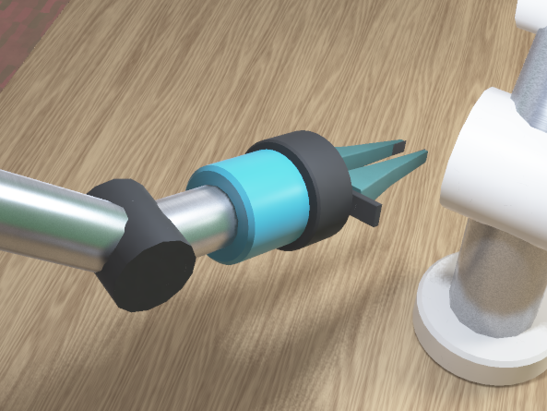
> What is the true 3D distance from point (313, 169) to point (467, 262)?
Roughly 0.258 meters
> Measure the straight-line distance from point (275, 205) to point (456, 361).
Roughly 0.329 meters
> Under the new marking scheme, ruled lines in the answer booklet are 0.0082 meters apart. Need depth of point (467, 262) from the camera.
Roughly 0.898 meters
